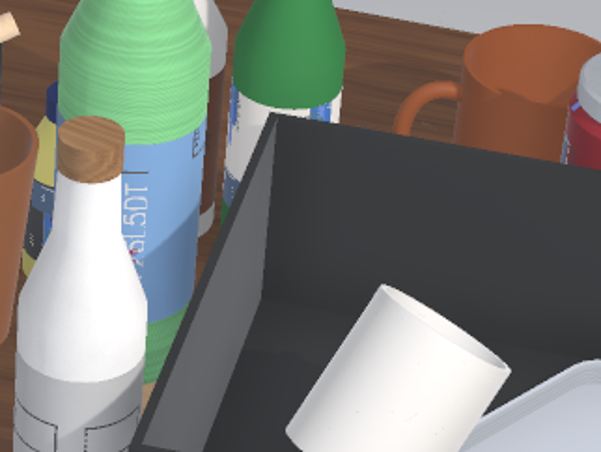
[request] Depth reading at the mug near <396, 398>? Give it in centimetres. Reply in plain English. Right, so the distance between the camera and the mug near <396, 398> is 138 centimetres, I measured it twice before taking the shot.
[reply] I'll go with the given 138 centimetres.
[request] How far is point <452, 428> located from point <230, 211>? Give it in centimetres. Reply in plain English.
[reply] 16 centimetres
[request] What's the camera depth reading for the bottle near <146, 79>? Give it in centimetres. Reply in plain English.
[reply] Depth: 141 centimetres.
